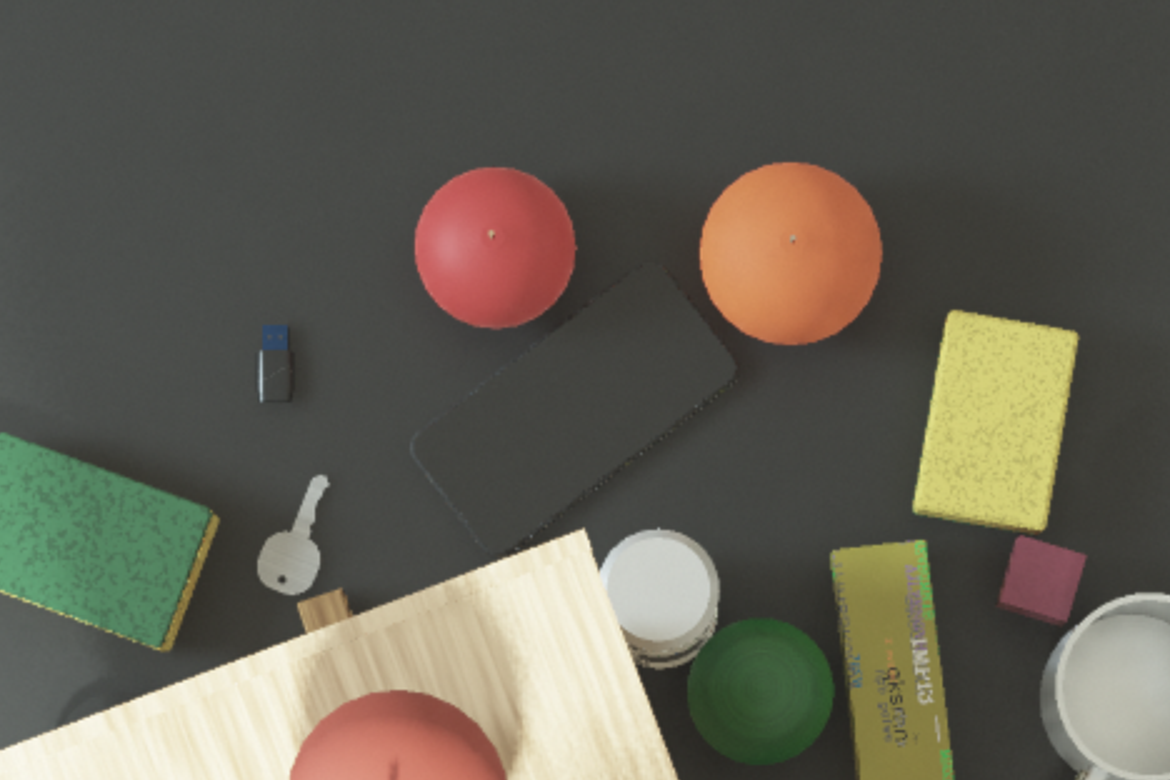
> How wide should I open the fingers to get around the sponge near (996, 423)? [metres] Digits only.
0.06
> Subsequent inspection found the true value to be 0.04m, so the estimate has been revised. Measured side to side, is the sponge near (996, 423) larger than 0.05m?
No
